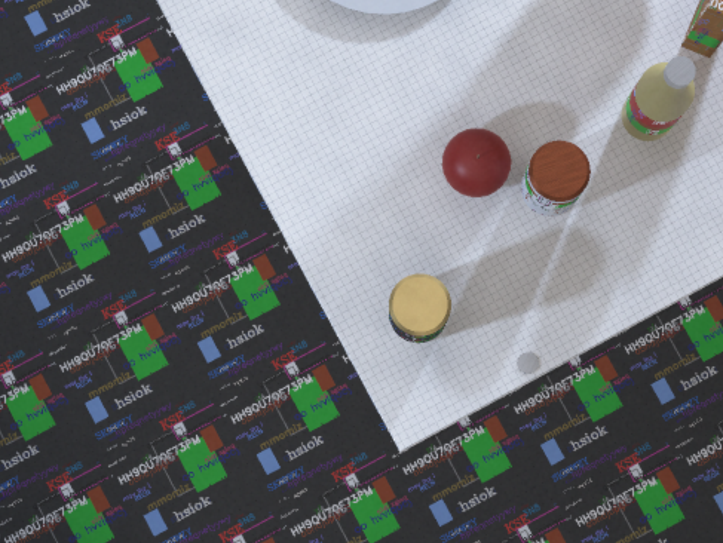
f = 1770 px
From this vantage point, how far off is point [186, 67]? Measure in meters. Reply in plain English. The range from the camera to point [186, 67] is 2.88 meters.
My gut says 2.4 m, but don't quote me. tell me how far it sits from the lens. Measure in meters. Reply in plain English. The camera depth at point [186, 67] is 2.88 meters.
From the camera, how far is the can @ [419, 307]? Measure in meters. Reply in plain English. The z-distance from the camera to the can @ [419, 307] is 1.86 meters.
